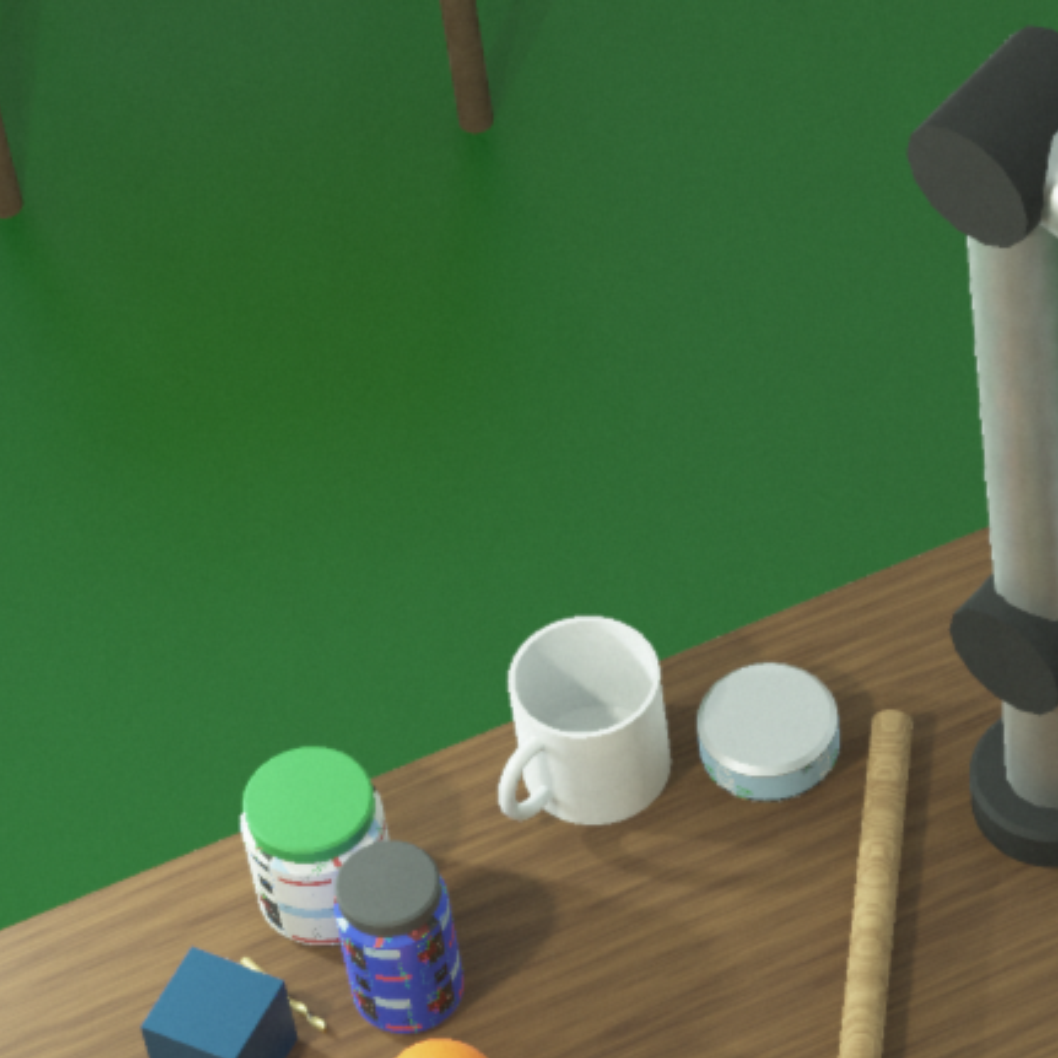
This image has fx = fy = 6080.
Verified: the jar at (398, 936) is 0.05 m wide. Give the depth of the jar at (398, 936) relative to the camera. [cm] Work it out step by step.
Actual span ≈ 5.0 cm (given)
Opposite edges: (345, 948), (453, 924)
Span in pixels = √((453 − 345)² + (948 − 924)²) = 111 px
Depth = focal length × actual span ÷ span in pixels = 6080 × 5.0 ÷ 111 = 273.9 cm
